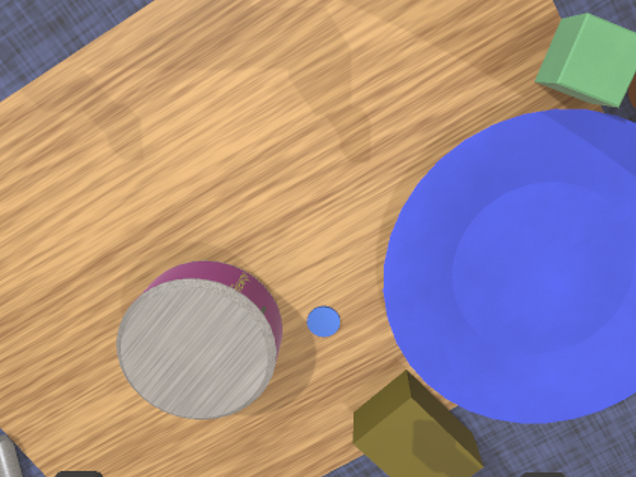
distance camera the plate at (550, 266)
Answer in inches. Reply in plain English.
The camera is 11.6 inches from the plate at (550, 266).
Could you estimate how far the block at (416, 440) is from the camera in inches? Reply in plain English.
I'd say 12.1 inches.
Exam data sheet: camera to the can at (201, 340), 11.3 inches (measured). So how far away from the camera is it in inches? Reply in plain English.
11.3 inches.
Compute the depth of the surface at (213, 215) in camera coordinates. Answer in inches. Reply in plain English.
That's 11.9 inches.
